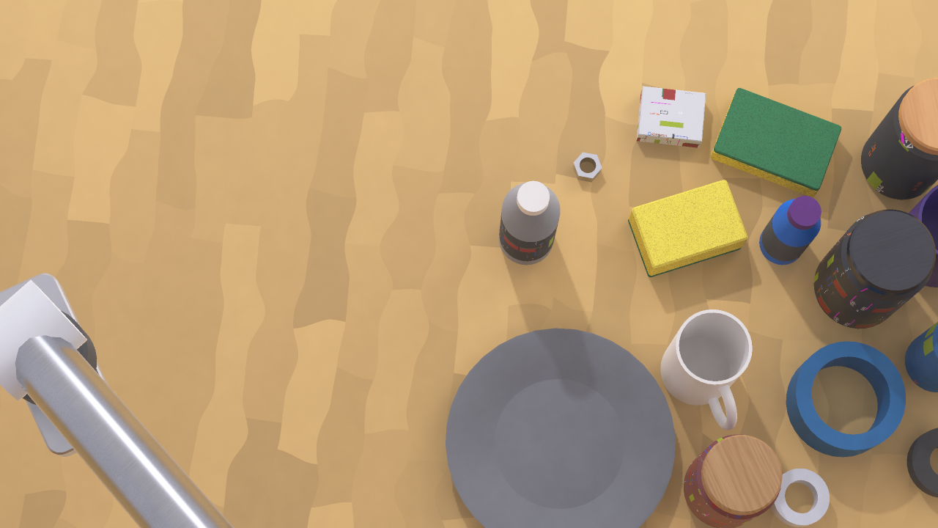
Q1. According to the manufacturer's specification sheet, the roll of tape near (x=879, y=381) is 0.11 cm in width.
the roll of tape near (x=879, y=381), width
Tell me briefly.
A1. About 0.11 metres, going by the photo. Is 0.11 cm a typo?

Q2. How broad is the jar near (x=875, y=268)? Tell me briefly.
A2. About 0.08 metres.

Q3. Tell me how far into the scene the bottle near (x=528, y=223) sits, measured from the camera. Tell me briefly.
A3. I'd say 1.55 metres.

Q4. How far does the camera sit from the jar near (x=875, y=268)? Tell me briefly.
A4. I'd say 1.51 metres.

